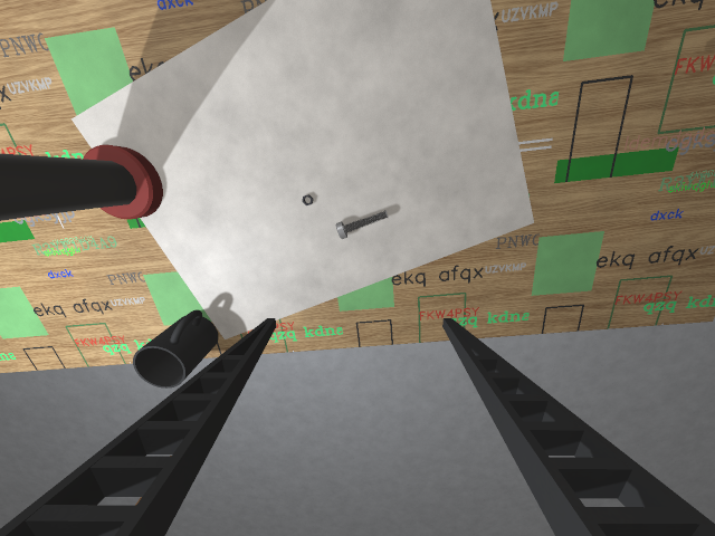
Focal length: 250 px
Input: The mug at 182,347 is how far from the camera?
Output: ~0.34 metres.
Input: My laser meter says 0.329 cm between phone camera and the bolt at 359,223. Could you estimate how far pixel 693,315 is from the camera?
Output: ~0.377 metres.
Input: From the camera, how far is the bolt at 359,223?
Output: Roughly 0.329 metres. The 0.329 cm figure must have the wrong number or unit.
